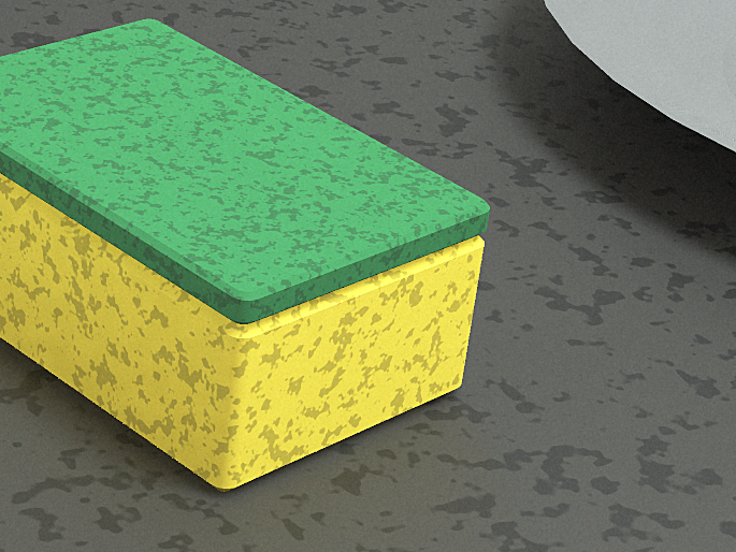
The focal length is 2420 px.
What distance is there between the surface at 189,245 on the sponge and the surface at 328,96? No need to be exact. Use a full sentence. The segment joining the surface at 189,245 on the sponge and the surface at 328,96 has a length of 15 centimeters.
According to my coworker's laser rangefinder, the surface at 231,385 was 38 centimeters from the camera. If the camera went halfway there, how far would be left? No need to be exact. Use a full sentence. Going by the figure you gave, it's 19 centimeters.
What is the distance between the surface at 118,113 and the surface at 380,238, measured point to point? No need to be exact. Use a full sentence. The Euclidean distance from the surface at 118,113 to the surface at 380,238 measures 6 centimeters.
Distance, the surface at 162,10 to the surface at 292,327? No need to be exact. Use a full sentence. Measured point to point, the surface at 162,10 and the surface at 292,327 are 19 centimeters apart.
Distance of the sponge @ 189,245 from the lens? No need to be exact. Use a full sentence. The camera is separated from the sponge @ 189,245 by 38 centimeters.
